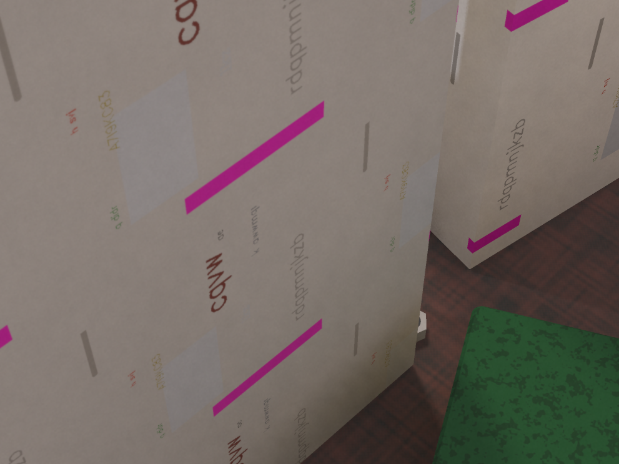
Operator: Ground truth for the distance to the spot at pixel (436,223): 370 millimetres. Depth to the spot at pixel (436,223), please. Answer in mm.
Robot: 370 millimetres
